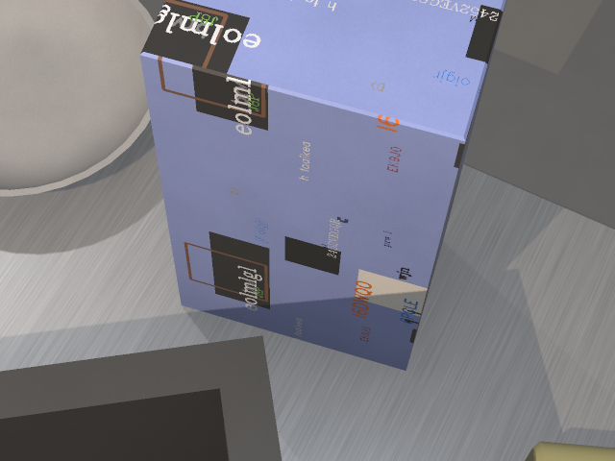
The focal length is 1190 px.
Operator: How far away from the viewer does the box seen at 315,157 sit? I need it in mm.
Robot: 341 millimetres
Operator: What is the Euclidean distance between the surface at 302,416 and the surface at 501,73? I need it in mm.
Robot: 1047 millimetres
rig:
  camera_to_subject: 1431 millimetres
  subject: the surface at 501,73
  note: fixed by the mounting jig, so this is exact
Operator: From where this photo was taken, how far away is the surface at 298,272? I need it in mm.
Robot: 408 millimetres
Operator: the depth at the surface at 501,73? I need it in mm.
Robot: 1431 millimetres
